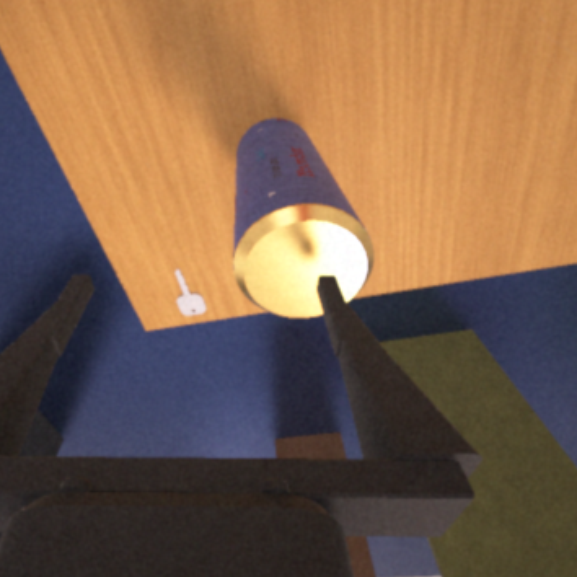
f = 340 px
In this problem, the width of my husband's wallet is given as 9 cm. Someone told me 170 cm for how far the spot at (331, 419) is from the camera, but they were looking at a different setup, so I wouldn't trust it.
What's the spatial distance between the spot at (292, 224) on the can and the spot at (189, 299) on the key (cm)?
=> About 21.3 cm.
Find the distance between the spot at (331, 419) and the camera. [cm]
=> About 213.6 cm.
